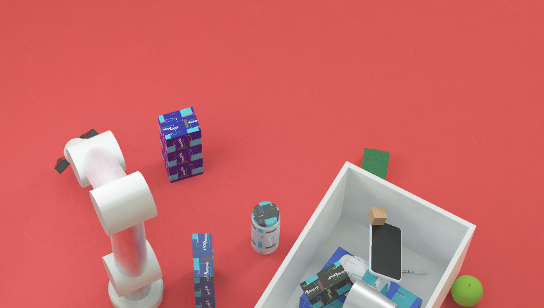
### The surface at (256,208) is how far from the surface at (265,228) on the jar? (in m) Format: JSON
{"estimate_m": 0.05}

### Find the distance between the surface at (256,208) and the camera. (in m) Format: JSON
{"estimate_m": 2.59}

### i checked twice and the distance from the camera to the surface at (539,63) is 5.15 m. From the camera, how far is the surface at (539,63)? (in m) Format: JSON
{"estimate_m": 5.15}

